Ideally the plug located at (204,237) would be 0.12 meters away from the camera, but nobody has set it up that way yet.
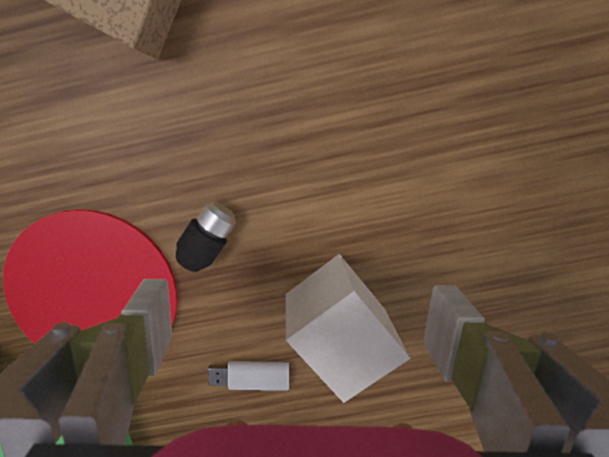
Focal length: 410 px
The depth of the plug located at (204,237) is 0.2 meters.
